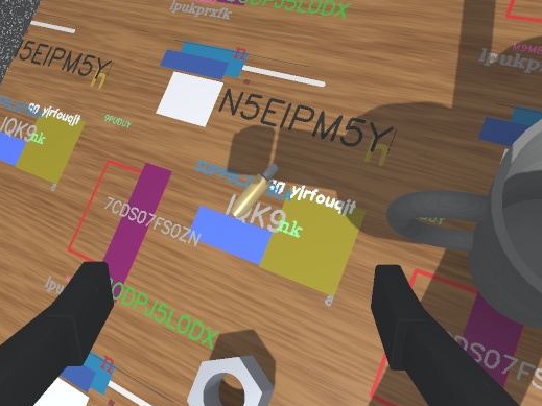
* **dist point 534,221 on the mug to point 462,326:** 6.4 cm.
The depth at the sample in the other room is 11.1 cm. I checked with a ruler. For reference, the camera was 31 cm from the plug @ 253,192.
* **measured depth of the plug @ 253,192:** 31 cm.
